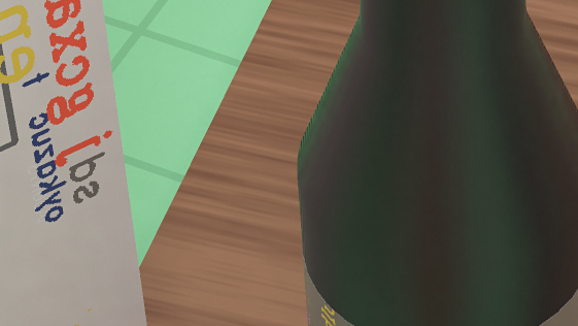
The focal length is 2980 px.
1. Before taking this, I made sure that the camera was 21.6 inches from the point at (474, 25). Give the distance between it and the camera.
21.6 inches.
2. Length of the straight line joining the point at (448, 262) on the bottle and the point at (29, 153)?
4.7 inches.
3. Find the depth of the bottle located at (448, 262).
22.6 inches.
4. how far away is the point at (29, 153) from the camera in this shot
25.7 inches.
